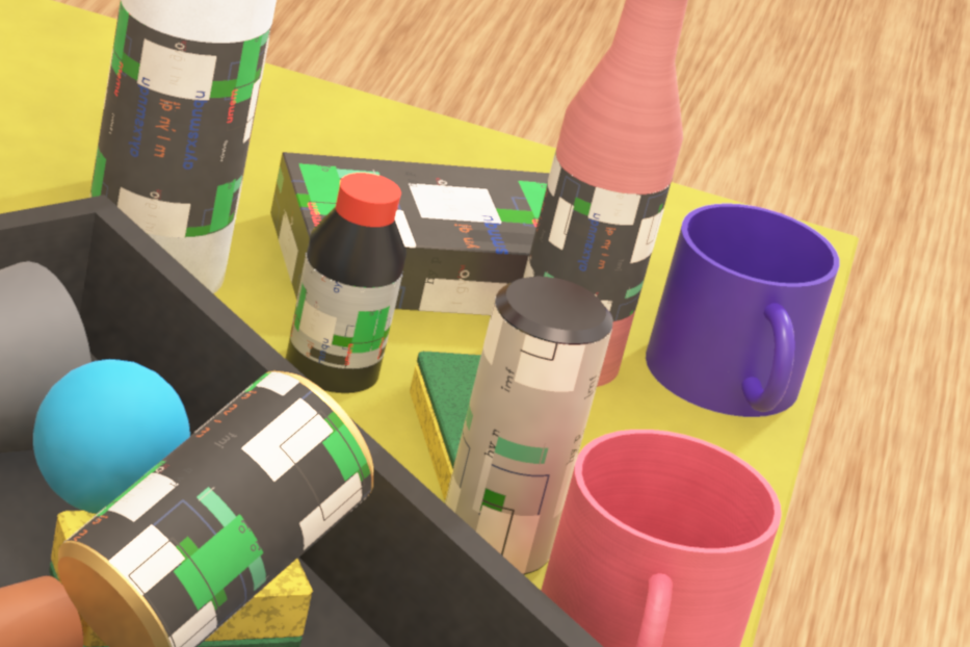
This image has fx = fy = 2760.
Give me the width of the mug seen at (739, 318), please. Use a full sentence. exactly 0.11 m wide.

The span of the mug seen at (739, 318) from edge to edge is 0.11 m.

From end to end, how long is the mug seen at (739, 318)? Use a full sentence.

The span of the mug seen at (739, 318) along its longest direction is 0.16 m.

